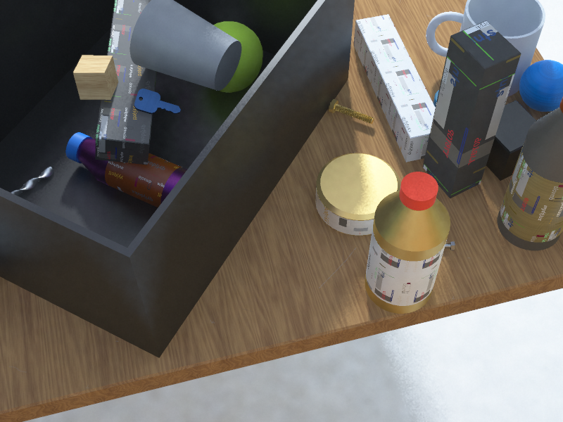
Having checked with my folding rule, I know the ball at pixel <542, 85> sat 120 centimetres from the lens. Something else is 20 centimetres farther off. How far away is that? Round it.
140 centimetres
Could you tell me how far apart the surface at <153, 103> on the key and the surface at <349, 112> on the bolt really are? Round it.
31 centimetres
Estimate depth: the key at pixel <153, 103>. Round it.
109 centimetres
